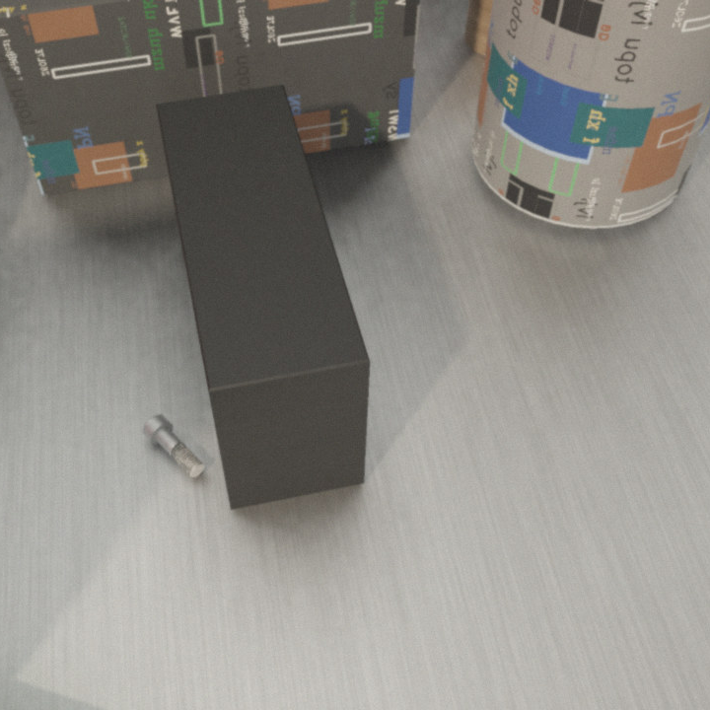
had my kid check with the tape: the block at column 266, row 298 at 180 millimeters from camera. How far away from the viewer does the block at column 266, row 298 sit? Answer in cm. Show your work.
Depth ≈ 18.0 cm (your figure)
So the depth is 18.0 cm.
